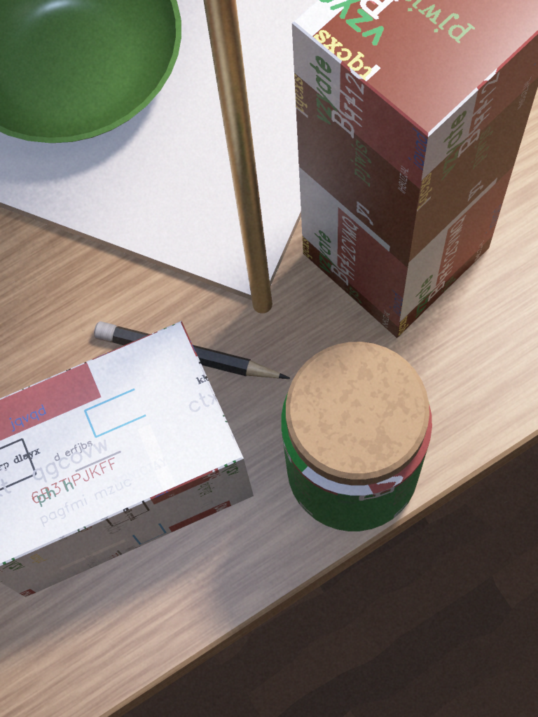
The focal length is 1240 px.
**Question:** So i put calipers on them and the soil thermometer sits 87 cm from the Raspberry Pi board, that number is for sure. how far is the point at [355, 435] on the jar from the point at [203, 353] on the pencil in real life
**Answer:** 13.8 cm

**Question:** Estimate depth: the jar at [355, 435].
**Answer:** 49.7 cm

